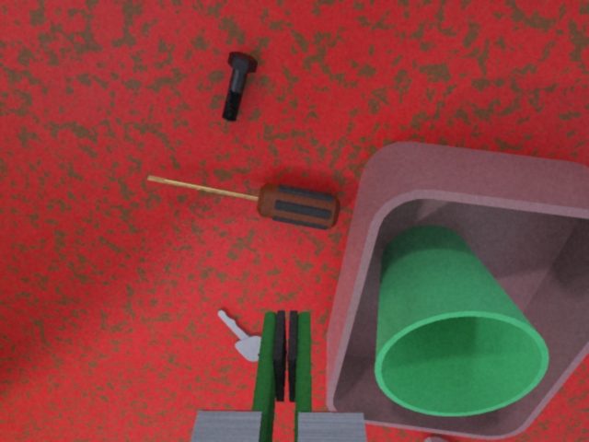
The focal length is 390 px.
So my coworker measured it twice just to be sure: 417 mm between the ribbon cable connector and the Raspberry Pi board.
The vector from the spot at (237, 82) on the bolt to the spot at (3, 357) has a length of 344 mm.
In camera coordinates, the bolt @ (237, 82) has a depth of 192 mm.
